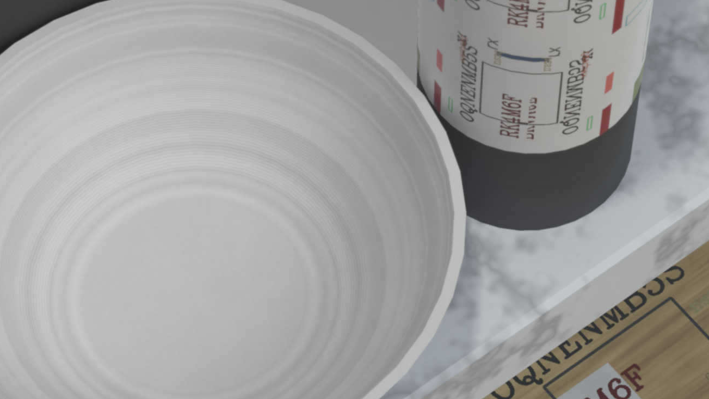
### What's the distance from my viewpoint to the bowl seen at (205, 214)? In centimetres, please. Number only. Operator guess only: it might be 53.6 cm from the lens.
79.8

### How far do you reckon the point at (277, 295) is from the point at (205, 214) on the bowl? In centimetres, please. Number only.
3.2

